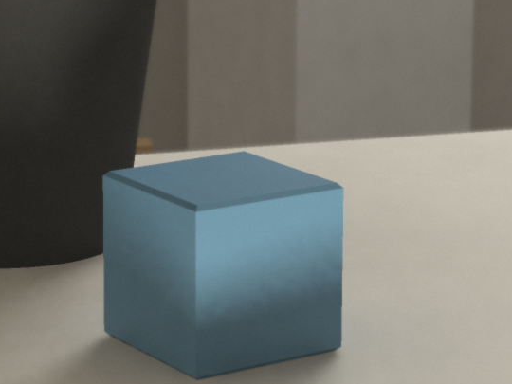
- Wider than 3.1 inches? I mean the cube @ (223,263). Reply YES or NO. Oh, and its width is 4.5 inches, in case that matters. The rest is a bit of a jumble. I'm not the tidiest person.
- YES
